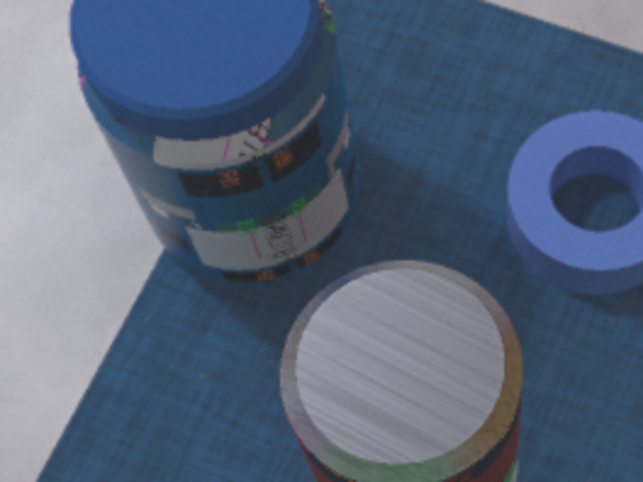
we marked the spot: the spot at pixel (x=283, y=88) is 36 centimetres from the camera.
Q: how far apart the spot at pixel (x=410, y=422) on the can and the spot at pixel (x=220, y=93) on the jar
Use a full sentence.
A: The straight-line distance between the spot at pixel (x=410, y=422) on the can and the spot at pixel (x=220, y=93) on the jar is 11.9 centimetres.
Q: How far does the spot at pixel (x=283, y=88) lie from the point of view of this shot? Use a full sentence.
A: Along the camera's viewing axis, the spot at pixel (x=283, y=88) is 36 centimetres out.
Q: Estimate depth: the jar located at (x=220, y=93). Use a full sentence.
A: Measured from the camera, the jar located at (x=220, y=93) is 35.5 centimetres away.
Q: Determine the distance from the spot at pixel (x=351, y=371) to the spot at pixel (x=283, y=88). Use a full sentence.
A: Taking depth into account, the spot at pixel (x=351, y=371) and the spot at pixel (x=283, y=88) are 10.4 centimetres apart.
